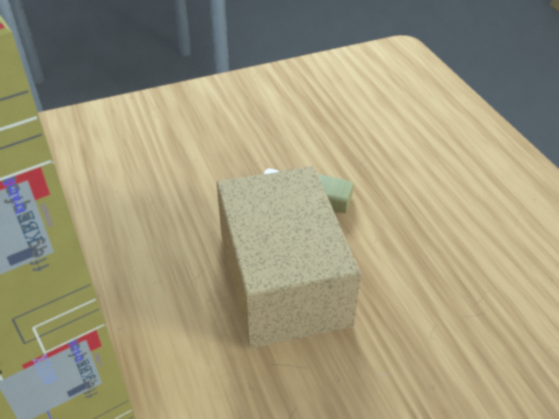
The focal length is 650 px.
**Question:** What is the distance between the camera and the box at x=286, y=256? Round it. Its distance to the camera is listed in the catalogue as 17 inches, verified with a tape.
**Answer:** 17 inches

